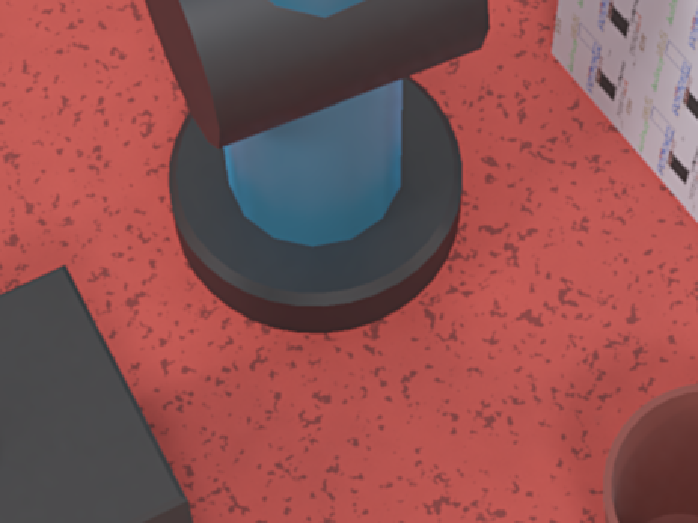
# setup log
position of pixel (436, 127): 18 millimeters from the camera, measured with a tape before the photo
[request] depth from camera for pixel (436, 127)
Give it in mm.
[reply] About 867 millimeters, going by the photo. Is 18 millimeters a typo?
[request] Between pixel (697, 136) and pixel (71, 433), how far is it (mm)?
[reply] Approximately 299 millimeters
